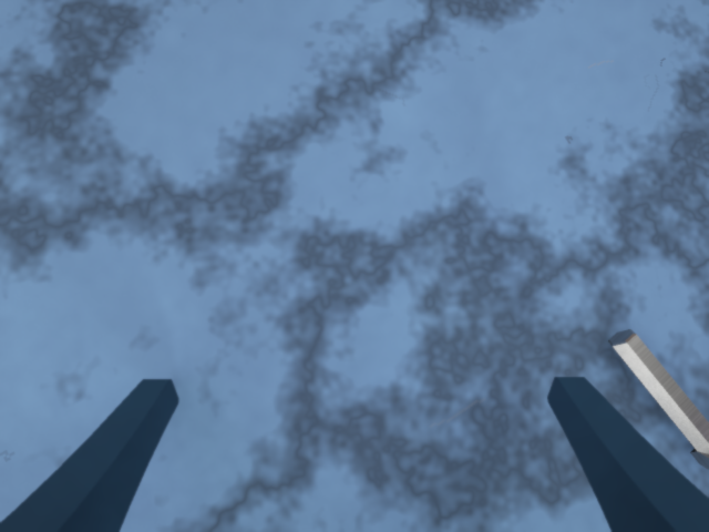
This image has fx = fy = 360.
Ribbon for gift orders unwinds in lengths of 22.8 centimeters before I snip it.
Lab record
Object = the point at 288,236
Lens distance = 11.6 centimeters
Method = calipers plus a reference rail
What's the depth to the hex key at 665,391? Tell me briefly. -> 11 centimeters.
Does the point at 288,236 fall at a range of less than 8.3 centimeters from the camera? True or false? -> false
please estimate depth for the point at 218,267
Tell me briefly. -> Depth: 11.3 centimeters.
